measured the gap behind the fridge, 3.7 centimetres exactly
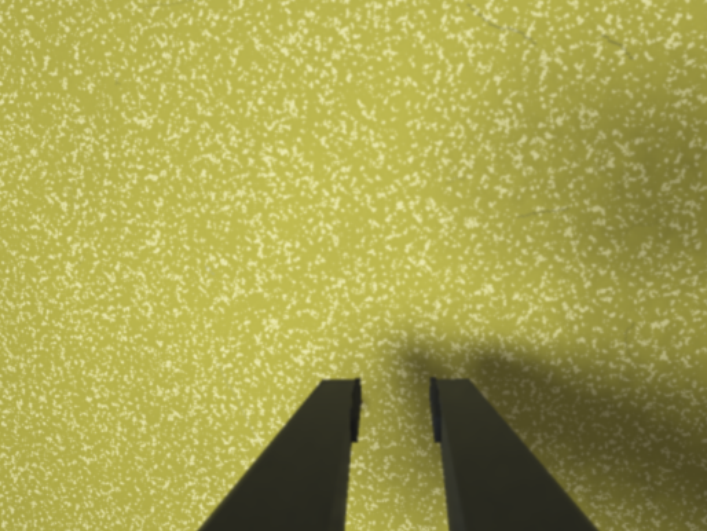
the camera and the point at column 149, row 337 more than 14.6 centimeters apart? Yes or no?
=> yes
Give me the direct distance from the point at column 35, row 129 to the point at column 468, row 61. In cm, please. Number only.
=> 12.6
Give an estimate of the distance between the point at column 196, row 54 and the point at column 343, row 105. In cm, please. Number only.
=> 4.2
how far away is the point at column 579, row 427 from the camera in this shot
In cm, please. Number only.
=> 15.5
